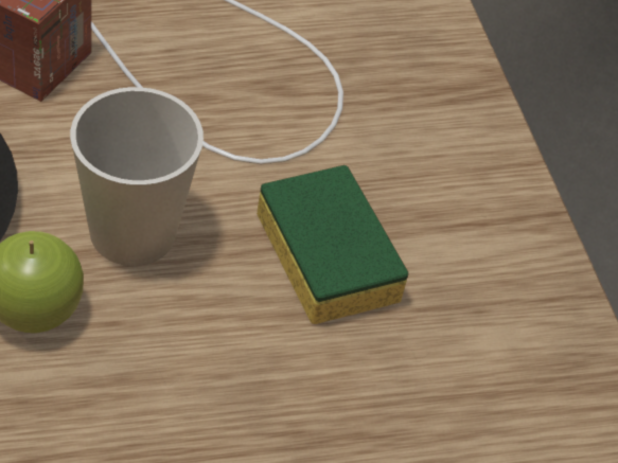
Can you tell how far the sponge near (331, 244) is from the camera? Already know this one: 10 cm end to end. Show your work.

Real span = 10.0 cm, as given
Opposite edges: (299, 175), (366, 311)
Span in pixels = √((366 − 299)² + (311 − 175)²) = 152 px
Focal length ≈ 1380 px
Depth = focal length × real span / span in pixels = 1380 × 10.0 / 152 = 90.8 cm
